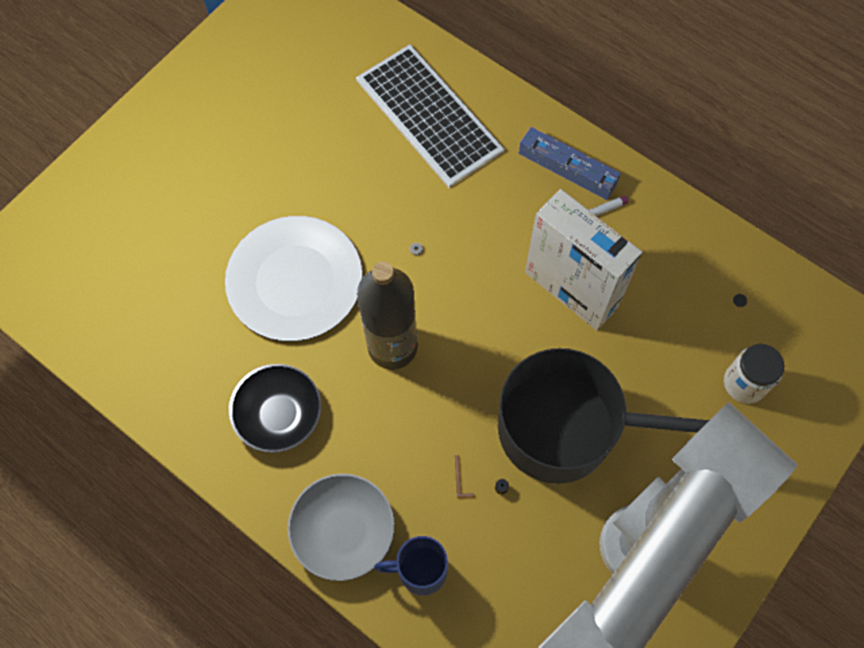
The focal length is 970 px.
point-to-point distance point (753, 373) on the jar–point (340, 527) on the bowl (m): 0.71
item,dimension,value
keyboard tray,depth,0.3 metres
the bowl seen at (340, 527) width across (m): 0.17
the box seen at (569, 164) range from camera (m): 1.79
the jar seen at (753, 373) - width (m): 0.07
